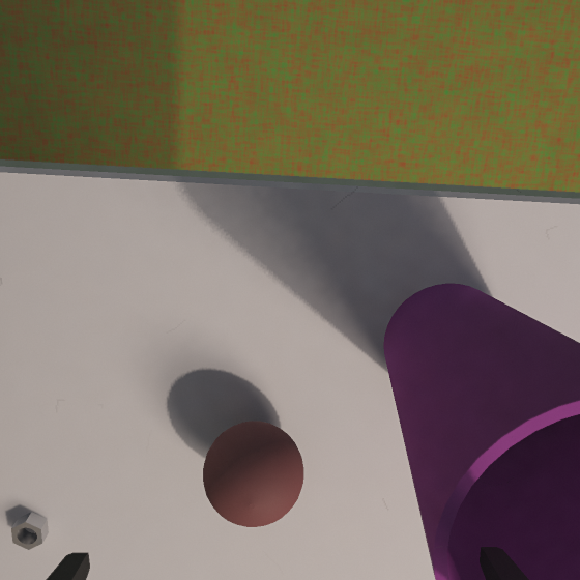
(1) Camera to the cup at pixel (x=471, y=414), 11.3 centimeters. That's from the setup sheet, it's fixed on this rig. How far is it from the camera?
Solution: 11.3 centimeters
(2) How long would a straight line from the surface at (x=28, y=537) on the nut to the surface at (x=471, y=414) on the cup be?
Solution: 19.6 centimeters
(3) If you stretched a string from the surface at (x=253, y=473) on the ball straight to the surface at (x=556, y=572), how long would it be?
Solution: 9.1 centimeters
